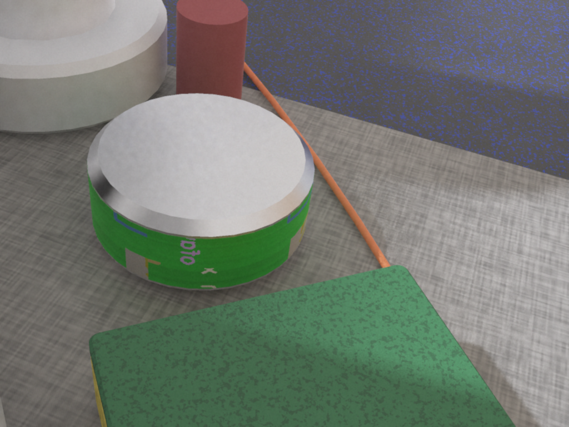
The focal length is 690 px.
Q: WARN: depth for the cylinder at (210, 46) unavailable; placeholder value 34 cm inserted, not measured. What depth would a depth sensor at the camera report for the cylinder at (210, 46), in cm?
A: about 31.6 centimetres
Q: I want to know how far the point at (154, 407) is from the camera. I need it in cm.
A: about 18.2 centimetres
